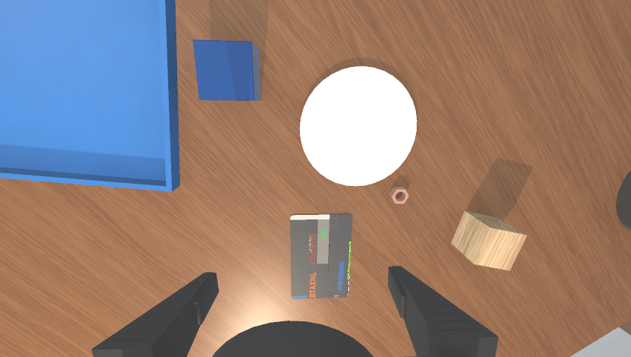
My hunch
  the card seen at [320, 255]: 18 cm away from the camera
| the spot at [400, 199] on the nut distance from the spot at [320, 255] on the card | 9 cm. |
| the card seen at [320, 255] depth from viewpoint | 24 cm. |
